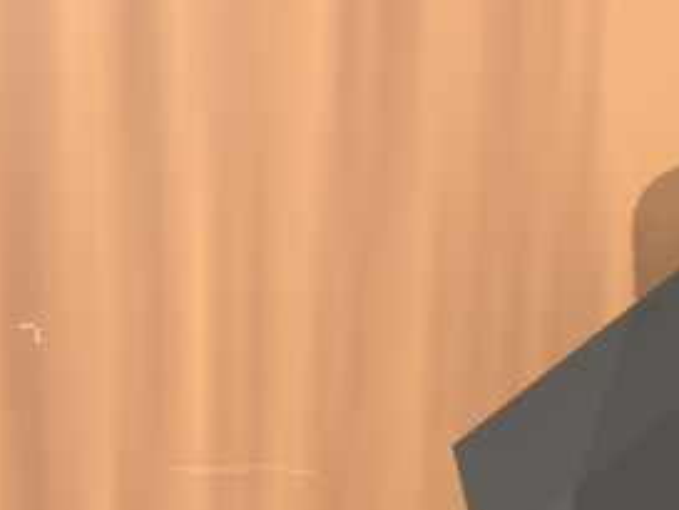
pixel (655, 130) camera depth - 143mm
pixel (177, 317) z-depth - 147mm
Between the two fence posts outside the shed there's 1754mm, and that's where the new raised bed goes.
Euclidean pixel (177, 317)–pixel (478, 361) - 30mm
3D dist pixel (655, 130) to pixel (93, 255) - 56mm
